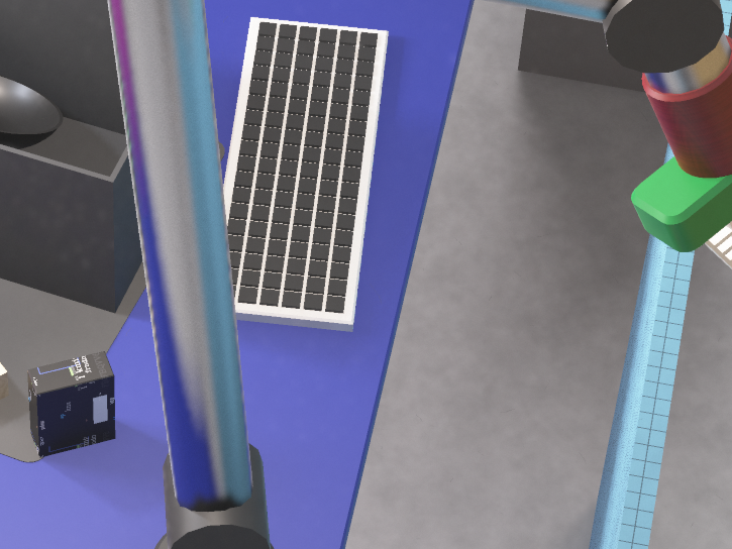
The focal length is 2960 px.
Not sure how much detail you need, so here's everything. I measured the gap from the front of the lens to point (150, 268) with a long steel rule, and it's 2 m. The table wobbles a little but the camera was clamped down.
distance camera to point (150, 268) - 2 m
